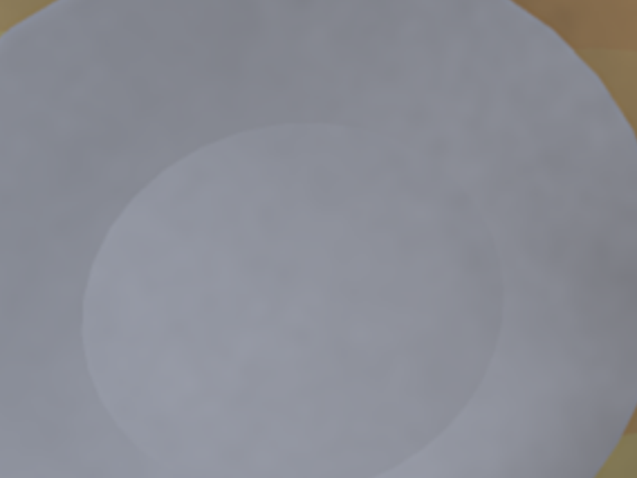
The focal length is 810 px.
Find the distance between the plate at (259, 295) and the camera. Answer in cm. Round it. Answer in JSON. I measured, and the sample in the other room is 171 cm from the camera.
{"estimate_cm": 24}
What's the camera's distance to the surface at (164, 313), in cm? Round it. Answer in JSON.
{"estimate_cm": 24}
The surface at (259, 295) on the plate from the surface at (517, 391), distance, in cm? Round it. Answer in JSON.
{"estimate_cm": 9}
